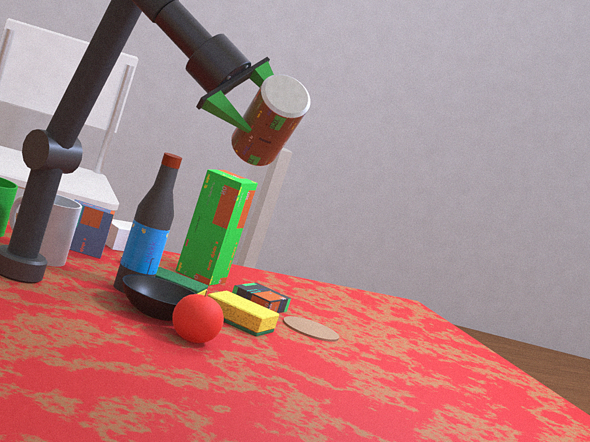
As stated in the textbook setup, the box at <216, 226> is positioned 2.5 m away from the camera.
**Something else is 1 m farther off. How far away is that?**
3.5 m

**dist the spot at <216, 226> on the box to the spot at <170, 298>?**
around 0.29 m

